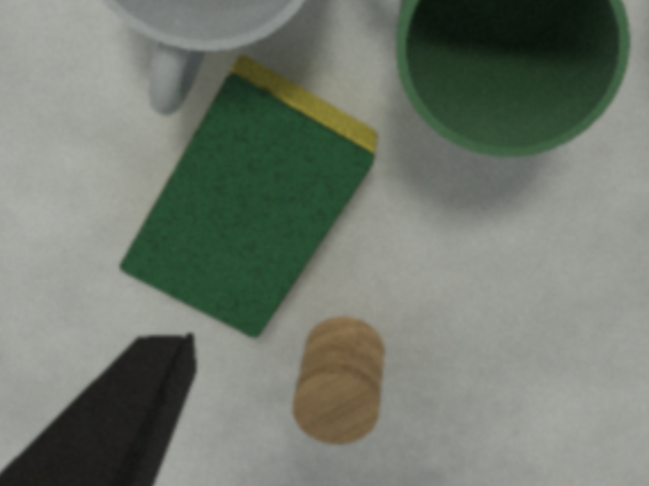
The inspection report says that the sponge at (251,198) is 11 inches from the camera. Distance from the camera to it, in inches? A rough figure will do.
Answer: 11 inches.
